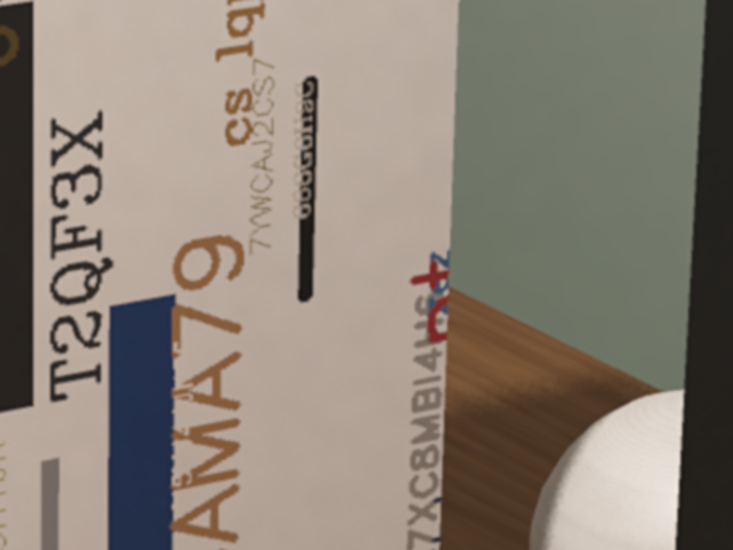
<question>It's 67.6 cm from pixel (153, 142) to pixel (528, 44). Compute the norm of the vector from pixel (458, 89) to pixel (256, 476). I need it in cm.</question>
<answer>68.2 cm</answer>
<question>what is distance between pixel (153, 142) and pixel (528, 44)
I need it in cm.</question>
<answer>67.6 cm</answer>
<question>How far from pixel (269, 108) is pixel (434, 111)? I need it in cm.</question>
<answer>3 cm</answer>
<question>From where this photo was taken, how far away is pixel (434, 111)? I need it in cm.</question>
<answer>65.9 cm</answer>
